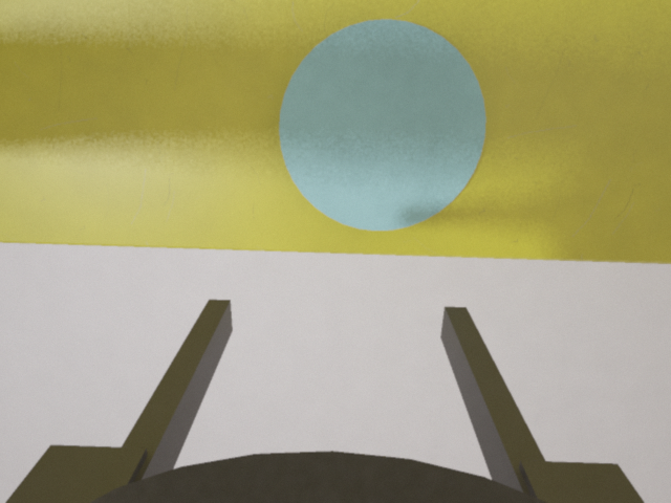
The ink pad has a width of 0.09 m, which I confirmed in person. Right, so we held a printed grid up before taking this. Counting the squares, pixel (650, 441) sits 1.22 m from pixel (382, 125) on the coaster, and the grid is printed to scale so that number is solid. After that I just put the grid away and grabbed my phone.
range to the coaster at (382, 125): 0.17 m
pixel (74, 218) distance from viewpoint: 0.19 m
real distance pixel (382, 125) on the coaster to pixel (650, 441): 1.22 m
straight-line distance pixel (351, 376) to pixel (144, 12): 0.95 m
